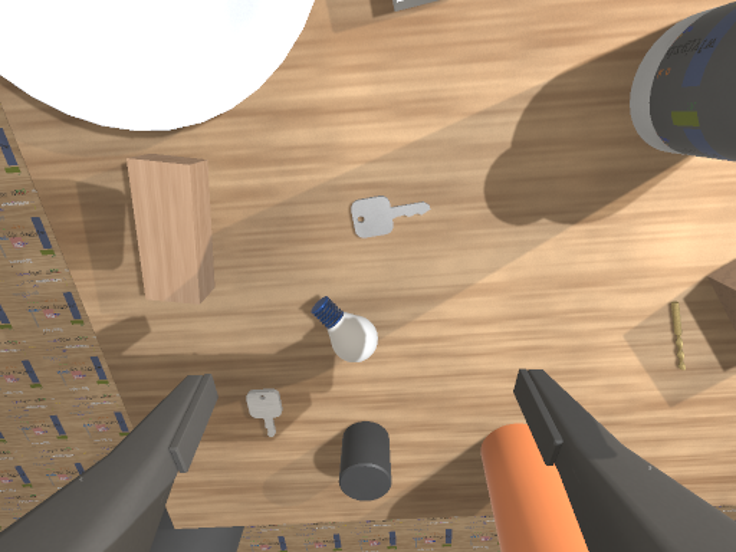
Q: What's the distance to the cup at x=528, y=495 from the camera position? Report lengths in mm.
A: About 223mm.
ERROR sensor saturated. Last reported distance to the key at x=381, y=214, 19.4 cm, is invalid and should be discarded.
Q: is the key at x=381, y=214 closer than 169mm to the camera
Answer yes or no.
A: No.
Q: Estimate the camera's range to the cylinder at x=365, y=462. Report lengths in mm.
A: About 242mm.
